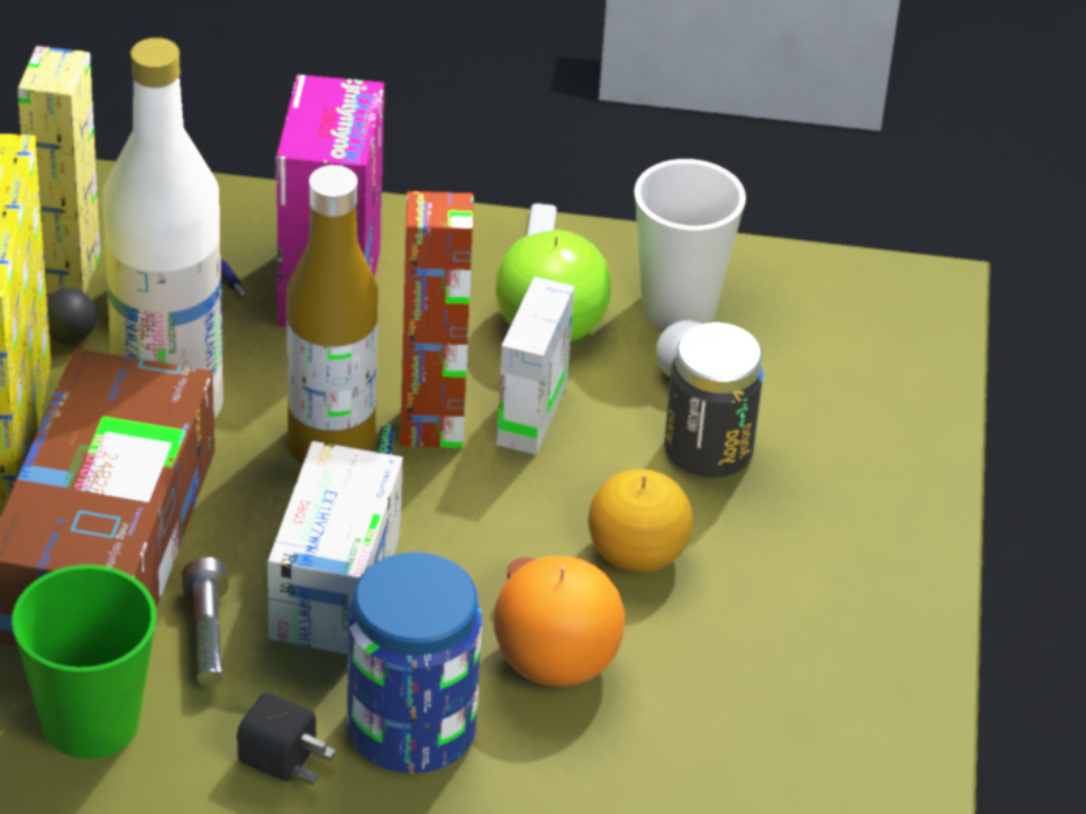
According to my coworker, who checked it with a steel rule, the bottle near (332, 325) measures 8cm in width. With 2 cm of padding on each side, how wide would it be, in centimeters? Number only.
12

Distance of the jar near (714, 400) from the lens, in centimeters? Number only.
290

